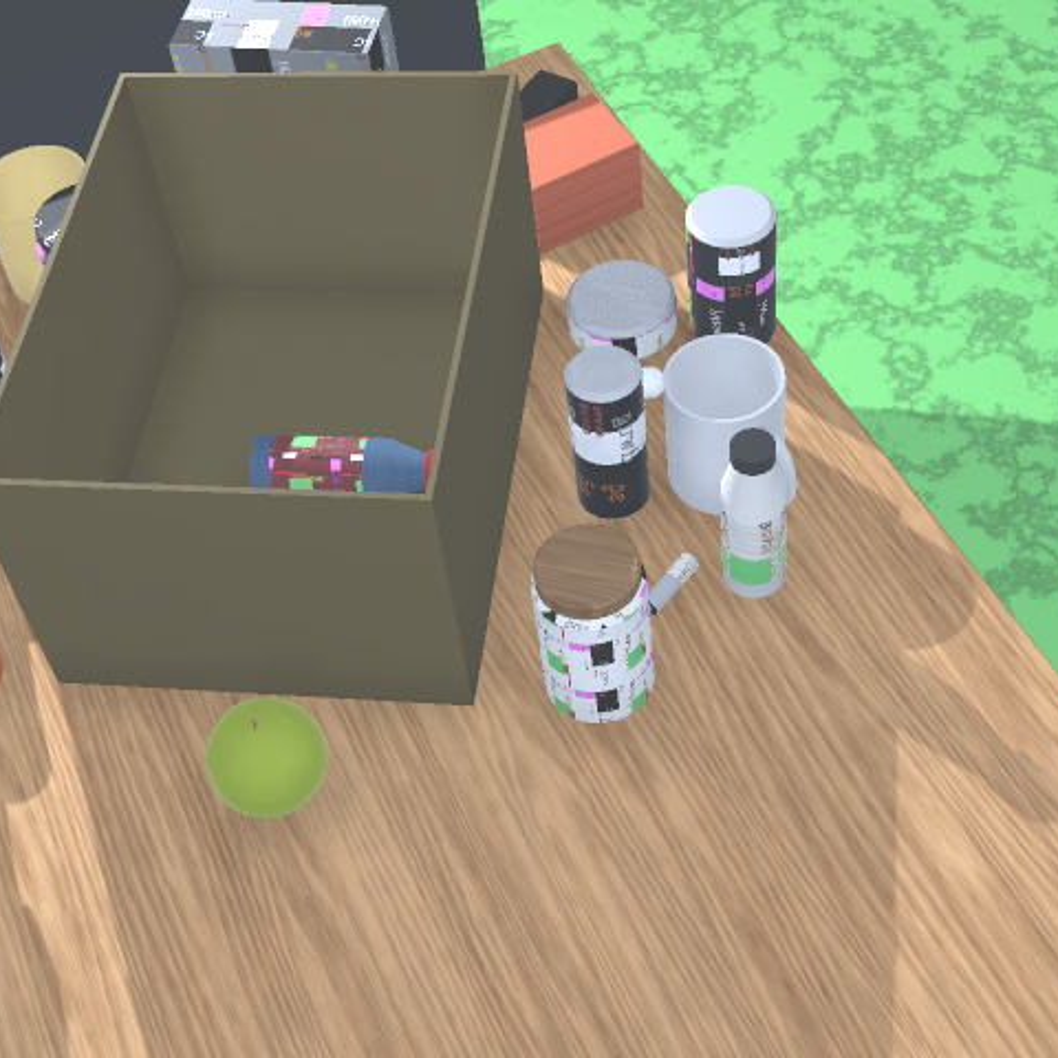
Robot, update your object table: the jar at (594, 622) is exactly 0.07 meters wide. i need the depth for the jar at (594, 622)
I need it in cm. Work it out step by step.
Physical size: about 7.0 cm (from the question)
Edge pixels: (539, 628), (649, 619)
Size in pixels = sqrt((649 - 539)^2 + (628 - 619)^2) = 110 px
Focal length: about 1980 px
Depth = focal length * physical size / size in pixels = 1980 * 7.0 / 110 = 126.0 cm
